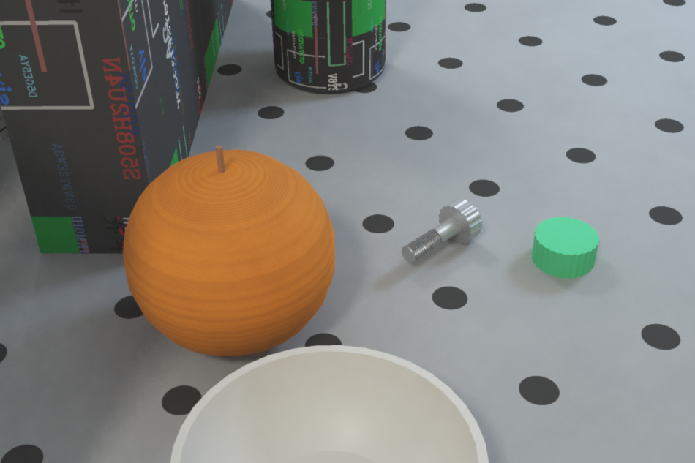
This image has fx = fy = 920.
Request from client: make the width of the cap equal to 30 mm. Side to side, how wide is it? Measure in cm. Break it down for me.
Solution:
Depth ≈ 39.1 cm
Opposite edges: (533, 242), (596, 252)
Span in the image = √((596 − 533)² + (252 − 242)²) = 64 px
Actual span = depth × span in the image / focal length = 39.1 × 64 / 920 = 2.7 cm
